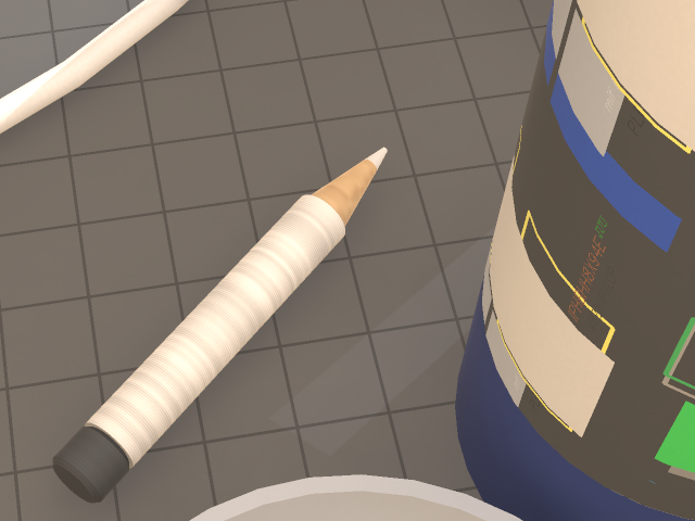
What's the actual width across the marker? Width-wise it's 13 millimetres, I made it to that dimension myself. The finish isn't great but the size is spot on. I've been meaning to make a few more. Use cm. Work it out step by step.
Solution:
Real span = 1.3 cm (your figure)
No estimate is needed, so the answer is 1.3 cm.
